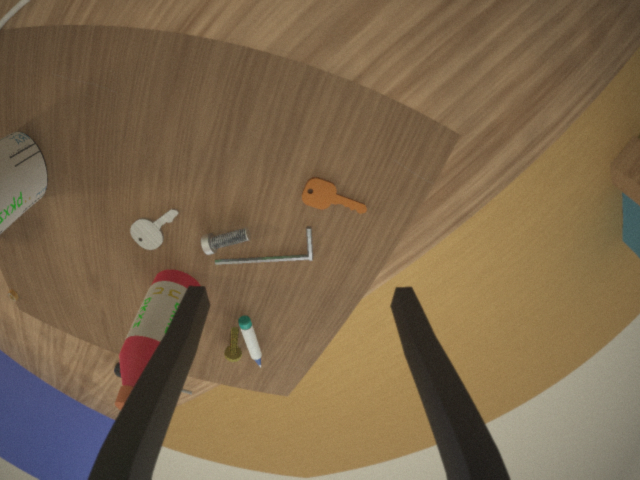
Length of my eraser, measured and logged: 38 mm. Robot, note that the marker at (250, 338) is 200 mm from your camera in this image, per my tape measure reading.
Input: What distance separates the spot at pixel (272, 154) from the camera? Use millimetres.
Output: 133 mm
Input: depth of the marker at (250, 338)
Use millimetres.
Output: 200 mm
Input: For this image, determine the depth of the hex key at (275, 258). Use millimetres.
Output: 166 mm
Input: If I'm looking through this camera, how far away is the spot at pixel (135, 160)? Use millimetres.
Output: 126 mm
